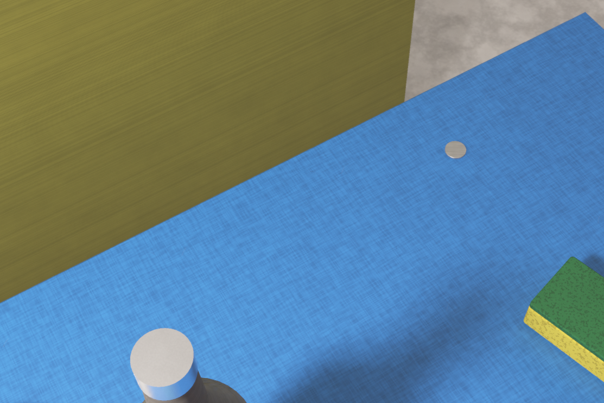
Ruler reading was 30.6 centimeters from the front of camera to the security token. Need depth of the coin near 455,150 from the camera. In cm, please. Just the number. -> 87.3
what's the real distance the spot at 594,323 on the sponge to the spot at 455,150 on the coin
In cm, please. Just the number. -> 21.8
